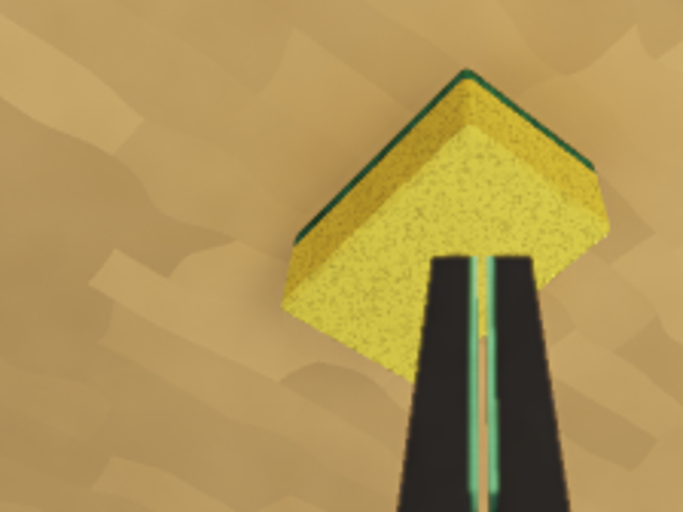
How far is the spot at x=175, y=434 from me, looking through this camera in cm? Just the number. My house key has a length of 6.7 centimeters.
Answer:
42
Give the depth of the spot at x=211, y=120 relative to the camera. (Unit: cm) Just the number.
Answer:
31
